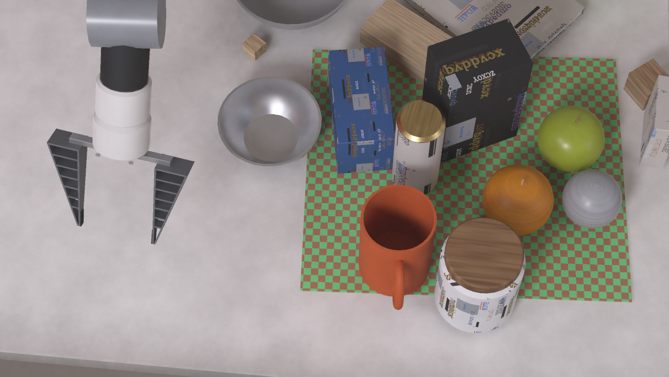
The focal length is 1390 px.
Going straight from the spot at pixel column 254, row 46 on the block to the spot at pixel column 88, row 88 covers 0.21 meters.
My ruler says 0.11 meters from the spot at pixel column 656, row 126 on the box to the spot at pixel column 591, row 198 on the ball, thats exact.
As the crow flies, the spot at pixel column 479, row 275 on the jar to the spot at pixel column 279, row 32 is 0.45 meters.
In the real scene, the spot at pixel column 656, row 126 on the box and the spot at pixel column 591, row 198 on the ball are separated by 0.11 meters, point to point.
